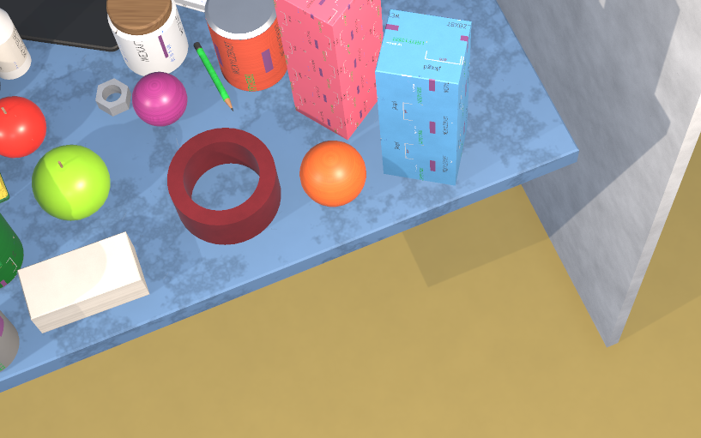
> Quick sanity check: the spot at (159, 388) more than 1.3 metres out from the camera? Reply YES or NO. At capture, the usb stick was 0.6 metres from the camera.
YES
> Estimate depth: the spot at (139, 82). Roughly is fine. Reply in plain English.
The camera is 1.3 metres from the spot at (139, 82).
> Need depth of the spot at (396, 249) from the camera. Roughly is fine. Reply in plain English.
Close to 2.1 metres.
